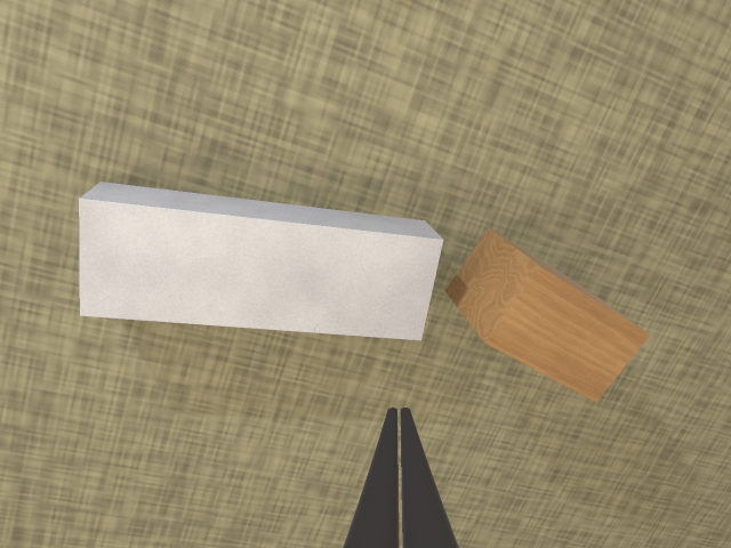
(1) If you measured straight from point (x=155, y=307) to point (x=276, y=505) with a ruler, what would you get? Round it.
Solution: approx. 13 cm
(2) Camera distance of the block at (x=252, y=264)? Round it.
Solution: approx. 19 cm
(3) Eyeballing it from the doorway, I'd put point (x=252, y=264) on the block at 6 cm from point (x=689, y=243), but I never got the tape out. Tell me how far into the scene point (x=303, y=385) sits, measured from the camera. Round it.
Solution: approx. 25 cm
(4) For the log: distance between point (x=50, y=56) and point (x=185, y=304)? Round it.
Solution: approx. 9 cm
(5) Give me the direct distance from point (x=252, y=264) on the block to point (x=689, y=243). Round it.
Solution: approx. 19 cm
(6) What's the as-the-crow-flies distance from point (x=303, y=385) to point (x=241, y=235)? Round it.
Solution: approx. 8 cm
